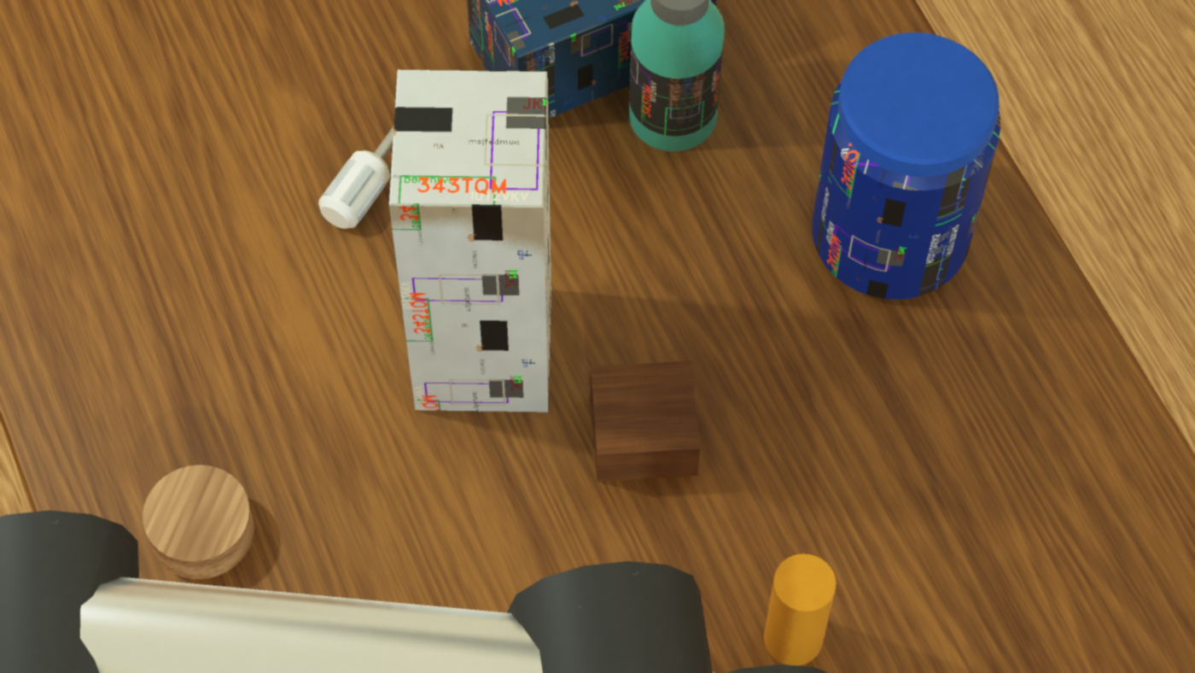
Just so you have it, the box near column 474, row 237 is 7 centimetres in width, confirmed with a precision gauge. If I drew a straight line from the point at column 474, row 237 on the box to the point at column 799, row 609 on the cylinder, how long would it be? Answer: 22.6 centimetres
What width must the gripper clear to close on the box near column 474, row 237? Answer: 7 centimetres
